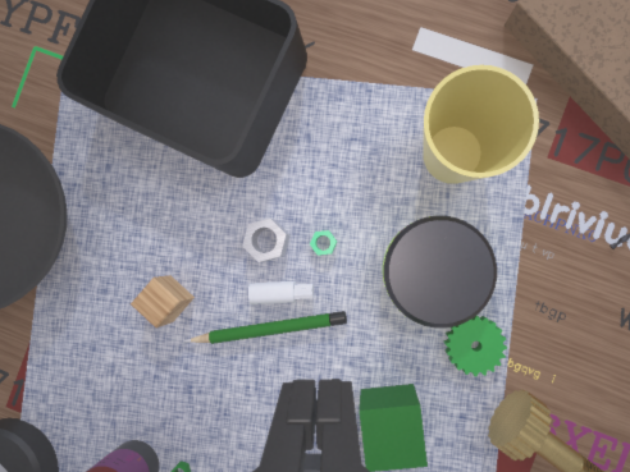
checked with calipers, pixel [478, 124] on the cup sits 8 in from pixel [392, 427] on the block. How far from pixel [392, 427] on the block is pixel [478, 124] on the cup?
8 in
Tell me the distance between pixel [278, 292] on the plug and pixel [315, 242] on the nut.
1.7 in
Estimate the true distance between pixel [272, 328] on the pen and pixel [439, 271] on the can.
4.8 in
